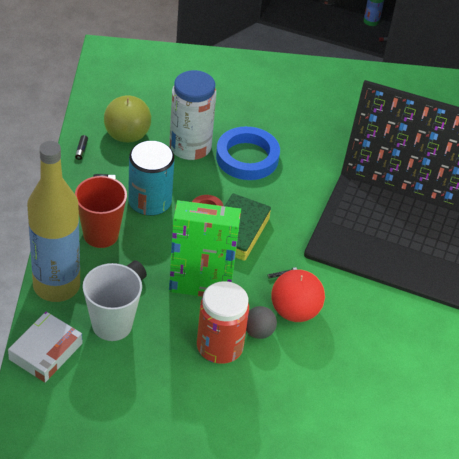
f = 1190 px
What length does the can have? 0.13 meters.
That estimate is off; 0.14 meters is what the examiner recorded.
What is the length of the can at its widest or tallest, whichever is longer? 0.14 meters.
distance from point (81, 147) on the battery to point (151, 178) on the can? 0.23 meters.
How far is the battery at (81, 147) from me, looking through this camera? 2.33 meters.
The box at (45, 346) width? 0.11 meters.
